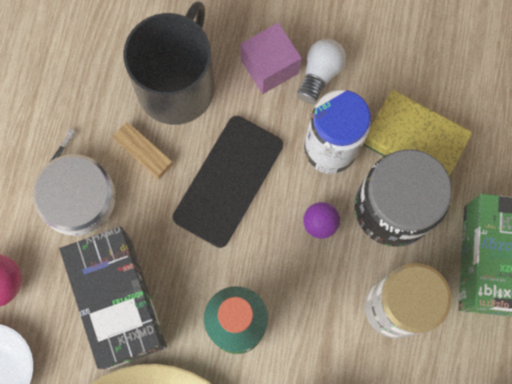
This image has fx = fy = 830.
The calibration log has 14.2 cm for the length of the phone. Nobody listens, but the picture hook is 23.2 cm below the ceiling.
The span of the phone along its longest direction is 14.2 cm.
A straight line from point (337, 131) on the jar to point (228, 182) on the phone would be 16.1 cm long.
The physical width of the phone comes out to 6.9 cm.
